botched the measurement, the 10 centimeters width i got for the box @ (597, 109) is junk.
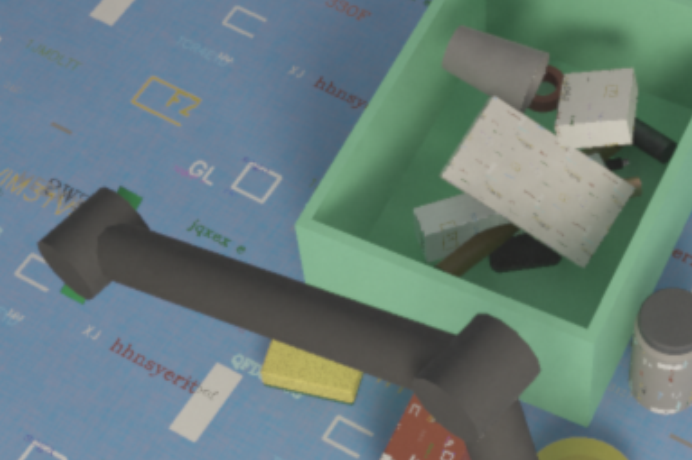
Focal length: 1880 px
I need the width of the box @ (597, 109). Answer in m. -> 0.07
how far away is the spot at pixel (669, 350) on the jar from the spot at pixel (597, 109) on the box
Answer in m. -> 0.26
